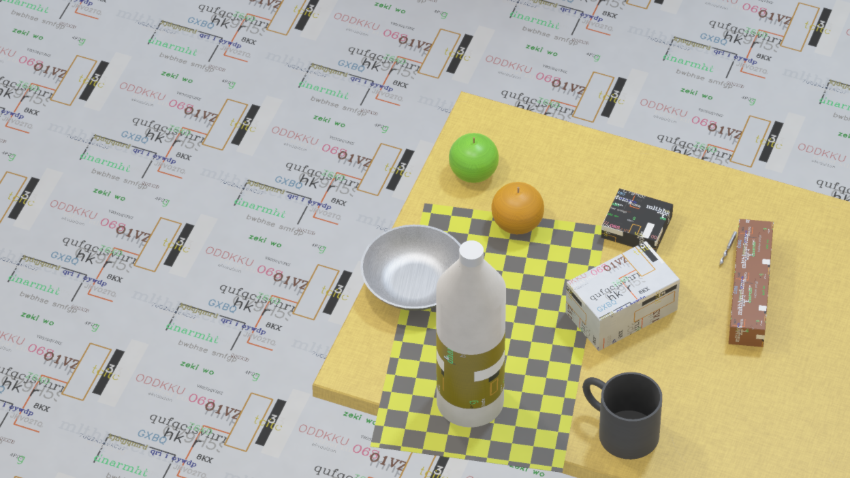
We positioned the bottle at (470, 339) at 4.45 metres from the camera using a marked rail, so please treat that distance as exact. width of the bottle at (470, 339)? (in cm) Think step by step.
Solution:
Distance from the camera = 445.0 cm, as given
Endpoints: (436, 333), (505, 333)
Apparent size = 505 - 436 = 69 px
Focal length ≈ 3520 px
Actual size = distance from the camera * apparent size / focal length = 445.0 * 69 / 3520 = 8.7 cm
